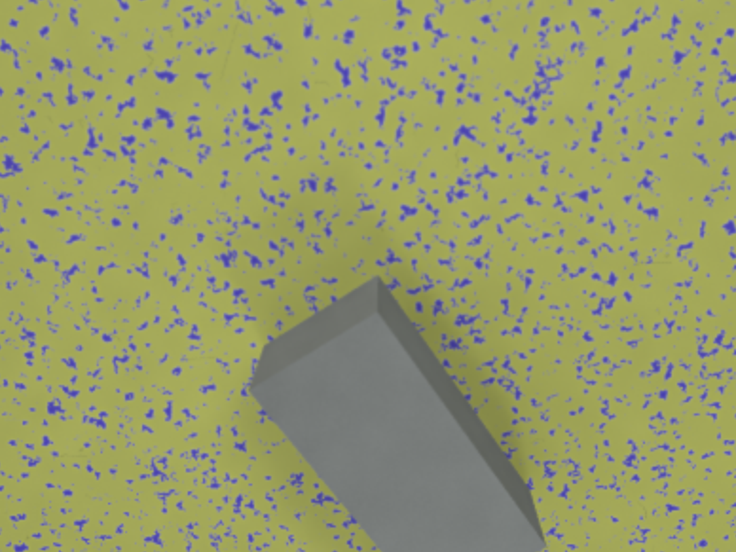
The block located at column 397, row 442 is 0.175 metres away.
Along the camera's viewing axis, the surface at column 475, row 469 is 0.177 metres out.
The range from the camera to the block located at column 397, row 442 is 0.175 metres.
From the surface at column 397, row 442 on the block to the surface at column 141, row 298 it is 0.071 metres.
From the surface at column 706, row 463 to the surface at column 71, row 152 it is 0.18 metres.
